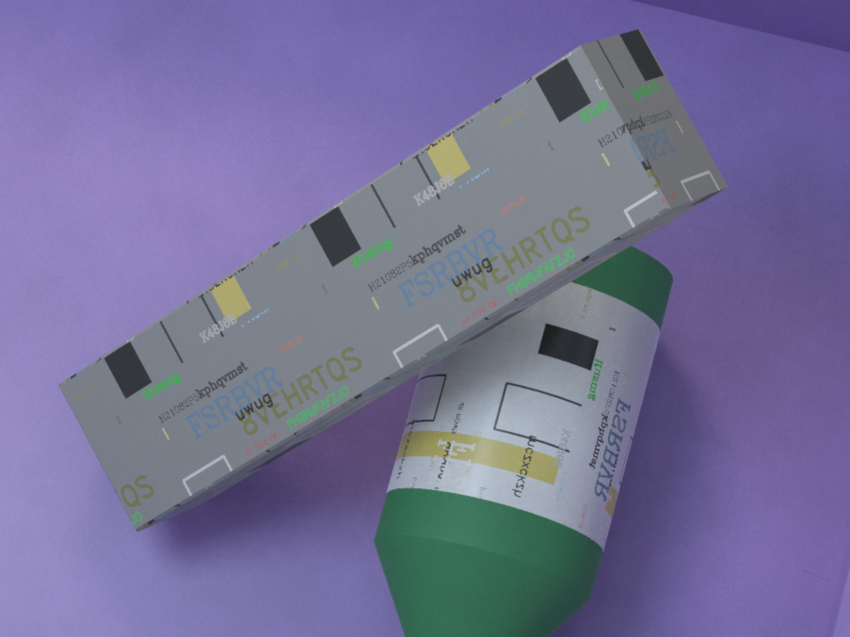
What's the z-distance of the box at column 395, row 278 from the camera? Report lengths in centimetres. ~87.8 centimeters
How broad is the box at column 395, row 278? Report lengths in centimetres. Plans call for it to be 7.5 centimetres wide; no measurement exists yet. ~4.8 centimeters
